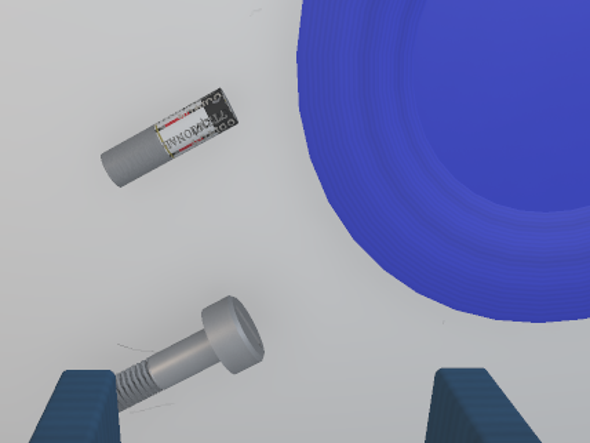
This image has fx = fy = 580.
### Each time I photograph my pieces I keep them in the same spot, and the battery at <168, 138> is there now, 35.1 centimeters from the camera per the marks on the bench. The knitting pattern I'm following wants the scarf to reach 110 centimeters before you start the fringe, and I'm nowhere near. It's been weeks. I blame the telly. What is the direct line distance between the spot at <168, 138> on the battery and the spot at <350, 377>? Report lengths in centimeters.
22.6

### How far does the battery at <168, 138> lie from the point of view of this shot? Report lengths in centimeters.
35.1

